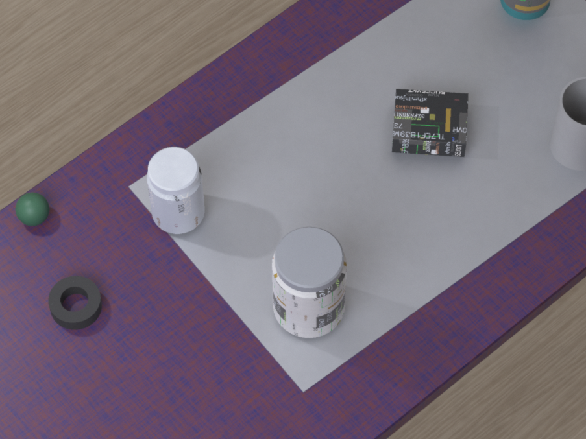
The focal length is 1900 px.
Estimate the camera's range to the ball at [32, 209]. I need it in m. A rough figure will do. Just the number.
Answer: 2.2
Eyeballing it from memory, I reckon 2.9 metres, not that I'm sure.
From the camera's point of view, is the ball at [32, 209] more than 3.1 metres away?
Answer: No
